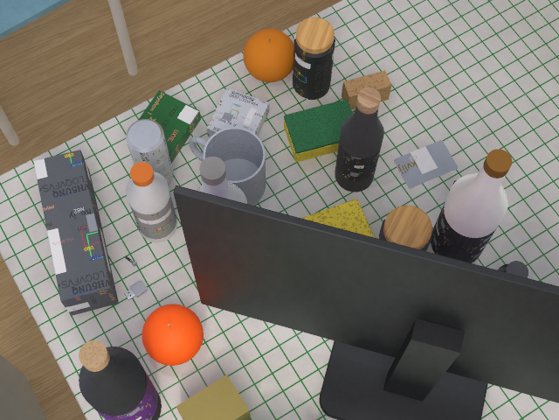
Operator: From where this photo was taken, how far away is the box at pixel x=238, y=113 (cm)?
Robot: 137.3 centimeters
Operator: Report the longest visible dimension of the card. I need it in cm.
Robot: 8.4 centimeters
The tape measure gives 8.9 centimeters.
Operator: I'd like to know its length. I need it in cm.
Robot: 8.9 centimeters
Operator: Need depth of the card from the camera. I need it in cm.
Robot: 145.5 centimeters
